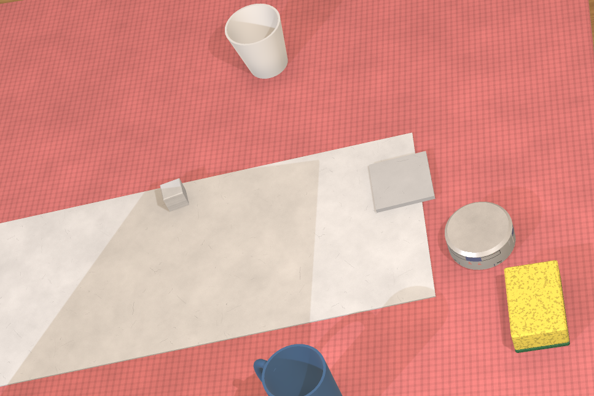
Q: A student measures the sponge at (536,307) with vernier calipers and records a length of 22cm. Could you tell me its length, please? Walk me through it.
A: True size = 22.0 cm, as given
Answer: 22.0 cm
